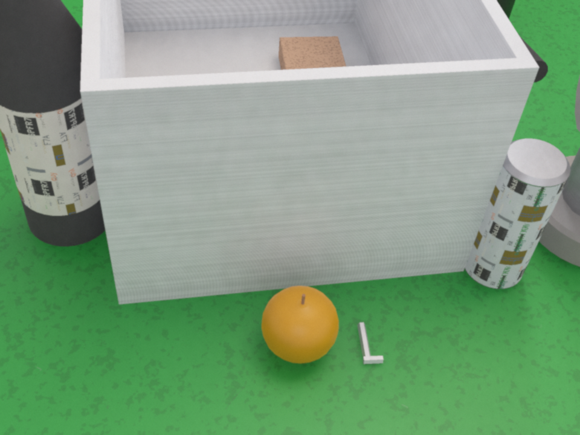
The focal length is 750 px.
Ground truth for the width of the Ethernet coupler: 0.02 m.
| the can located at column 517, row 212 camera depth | 0.58 m. |
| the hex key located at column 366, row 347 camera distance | 0.598 m. |
